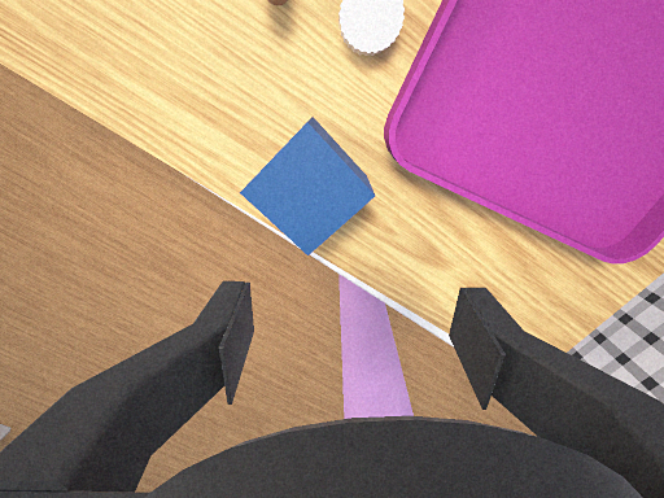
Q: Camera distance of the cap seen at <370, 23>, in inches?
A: I'd estimate 7.8 inches.
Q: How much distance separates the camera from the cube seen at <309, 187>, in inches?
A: The camera is 7.8 inches from the cube seen at <309, 187>.
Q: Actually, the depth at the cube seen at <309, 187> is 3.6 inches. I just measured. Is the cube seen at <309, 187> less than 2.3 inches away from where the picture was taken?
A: No.
